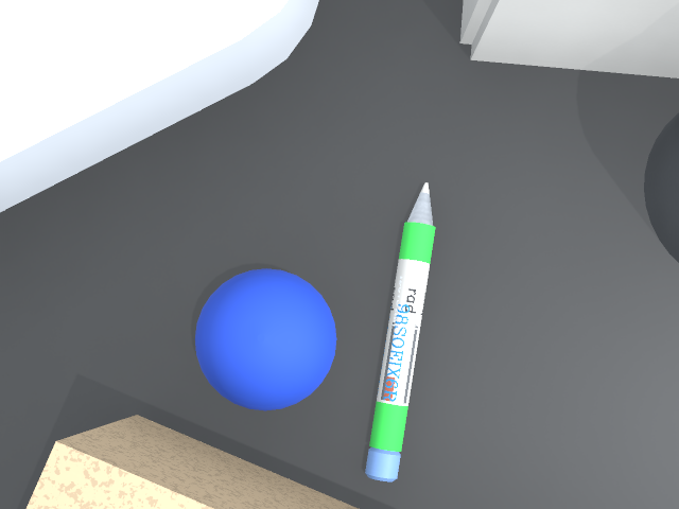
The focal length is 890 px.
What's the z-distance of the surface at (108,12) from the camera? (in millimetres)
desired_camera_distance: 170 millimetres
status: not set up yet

265

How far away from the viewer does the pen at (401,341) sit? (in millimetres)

249

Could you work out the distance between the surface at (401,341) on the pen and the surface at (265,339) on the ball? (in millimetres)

46

